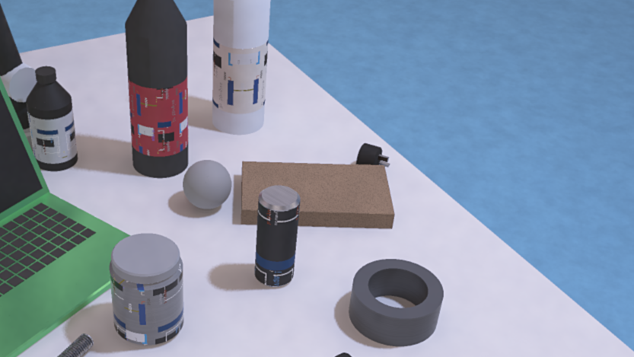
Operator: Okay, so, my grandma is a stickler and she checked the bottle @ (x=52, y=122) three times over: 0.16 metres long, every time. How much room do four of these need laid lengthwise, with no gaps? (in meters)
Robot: 0.64 metres
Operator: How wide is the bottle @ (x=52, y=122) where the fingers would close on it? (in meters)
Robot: 0.06 metres
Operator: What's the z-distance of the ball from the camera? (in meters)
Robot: 1.26 metres
